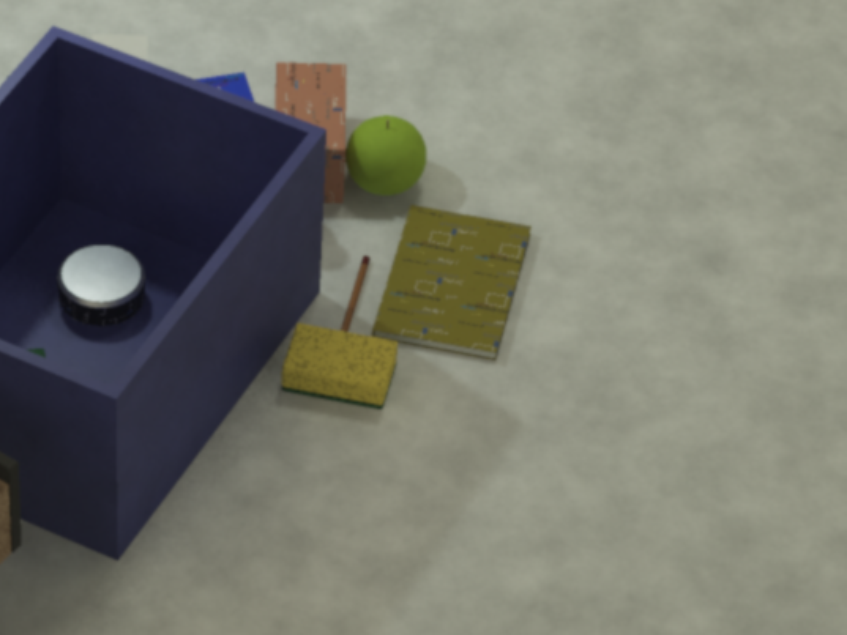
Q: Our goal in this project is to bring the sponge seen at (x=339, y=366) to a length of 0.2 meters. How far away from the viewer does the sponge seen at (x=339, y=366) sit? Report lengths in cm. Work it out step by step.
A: True size: about 10.3 cm
Opposite edges: (286, 356), (391, 376)
Size in pixels = sqrt((391 - 286)^2 + (376 - 356)^2) = 107 px
Focal length: about 4050 px
Distance from the camera = focal length * true size / size in pixels = 4050 * 10.3 / 107 = 389.9 cm
